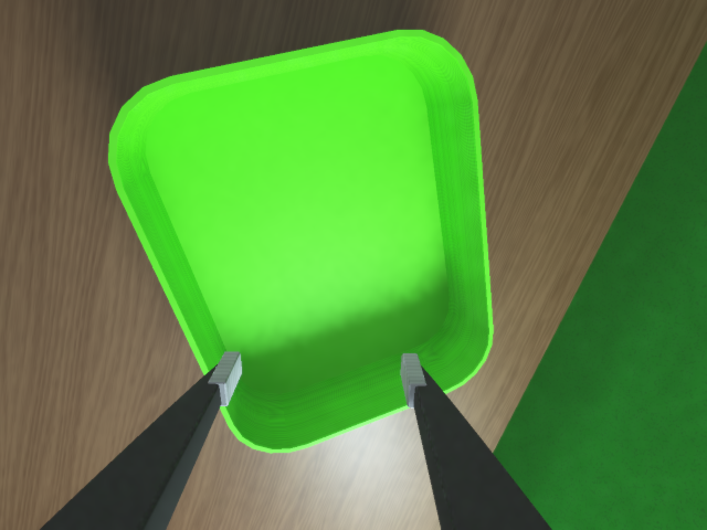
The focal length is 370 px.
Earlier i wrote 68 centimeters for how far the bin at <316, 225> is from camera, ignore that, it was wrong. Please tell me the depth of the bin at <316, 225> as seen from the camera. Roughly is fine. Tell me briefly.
The bin at <316, 225> sits about 33 centimeters away.
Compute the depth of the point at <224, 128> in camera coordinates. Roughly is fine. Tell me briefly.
I'd say 28 centimeters.
